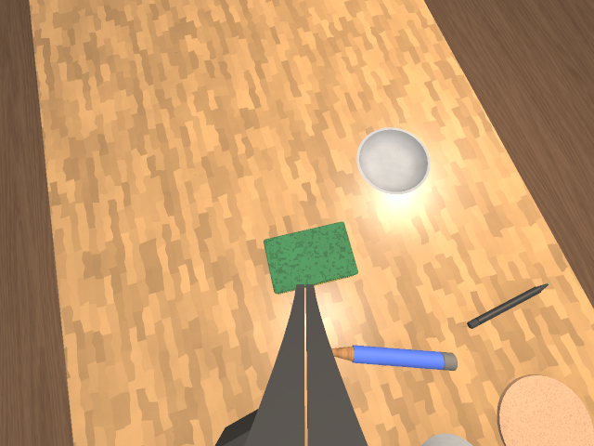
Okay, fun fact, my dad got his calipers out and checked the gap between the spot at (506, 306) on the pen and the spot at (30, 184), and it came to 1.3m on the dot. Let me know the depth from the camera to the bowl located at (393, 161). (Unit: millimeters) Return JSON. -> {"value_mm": 338}
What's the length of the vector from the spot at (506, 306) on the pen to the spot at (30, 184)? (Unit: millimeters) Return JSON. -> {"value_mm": 1300}
